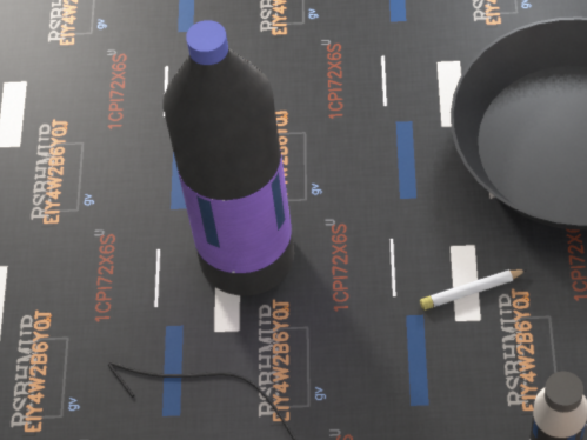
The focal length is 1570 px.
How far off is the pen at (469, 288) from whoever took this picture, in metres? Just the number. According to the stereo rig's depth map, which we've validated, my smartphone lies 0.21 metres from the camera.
1.4
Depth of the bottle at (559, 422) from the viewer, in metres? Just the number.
1.24
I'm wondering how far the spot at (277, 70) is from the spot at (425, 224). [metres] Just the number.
0.23
